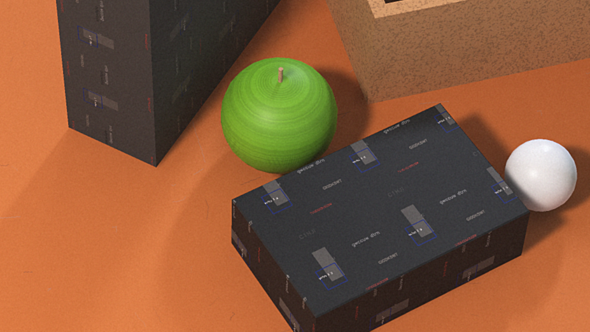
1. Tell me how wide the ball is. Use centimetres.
3.7cm
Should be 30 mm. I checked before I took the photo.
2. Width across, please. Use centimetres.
3cm
